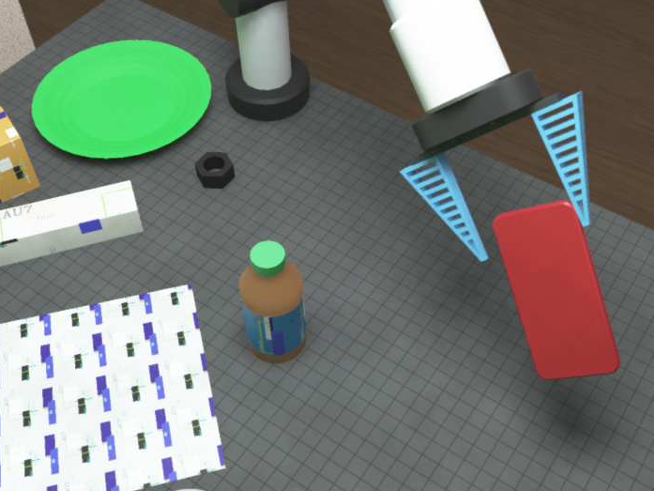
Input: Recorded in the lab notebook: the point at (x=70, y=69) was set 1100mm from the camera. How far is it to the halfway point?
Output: 550mm
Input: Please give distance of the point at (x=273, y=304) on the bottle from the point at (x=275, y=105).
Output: 349mm
